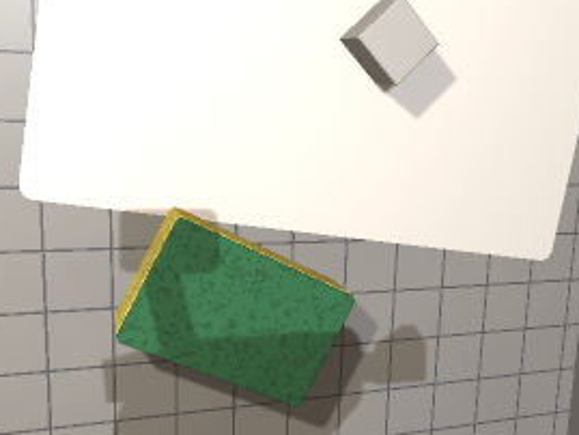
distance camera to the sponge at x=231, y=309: 404 mm
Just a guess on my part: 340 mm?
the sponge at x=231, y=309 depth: 404 mm
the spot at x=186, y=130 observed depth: 417 mm
